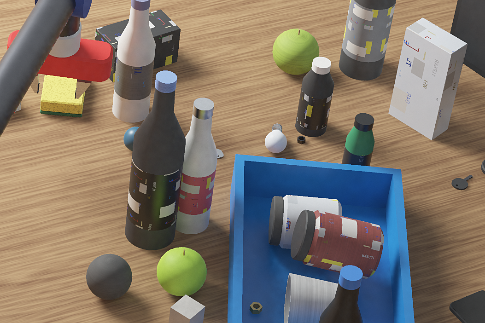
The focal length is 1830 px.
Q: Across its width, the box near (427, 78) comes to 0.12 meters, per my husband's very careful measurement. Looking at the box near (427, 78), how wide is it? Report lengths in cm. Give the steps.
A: Actual span = 12.0 cm (from the question)
No estimate is needed, so the answer is 12.0 cm.
